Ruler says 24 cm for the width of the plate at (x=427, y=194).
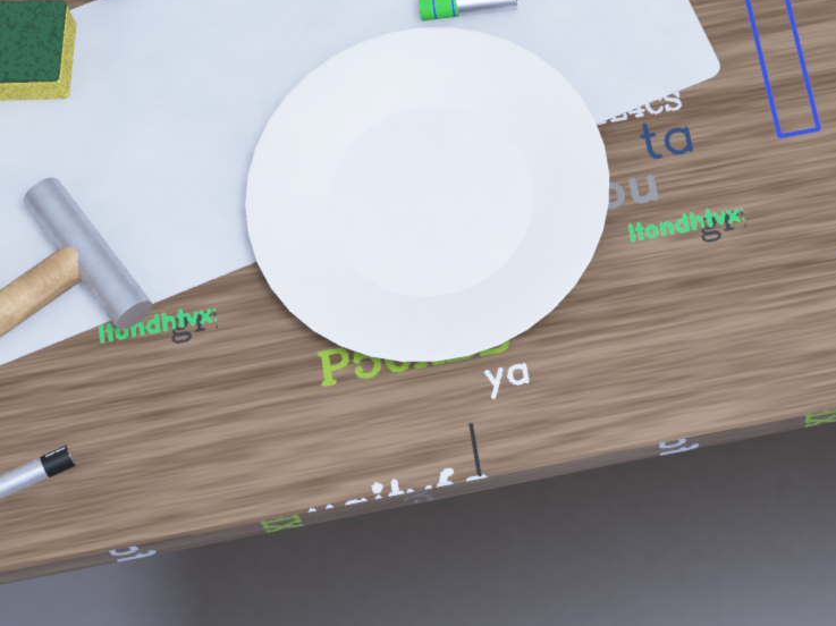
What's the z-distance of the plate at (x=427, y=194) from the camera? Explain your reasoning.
Physical size ≈ 24.0 cm, as given
Endpoints: (254, 252), (600, 136)
Size in the image = sqrt((600 - 254)^2 + (252 - 136)^2) = 365 px
Focal length ≈ 2430 px
Depth = focal length * physical size / size in the image = 2430 * 24.0 / 365 = 159.8 cm
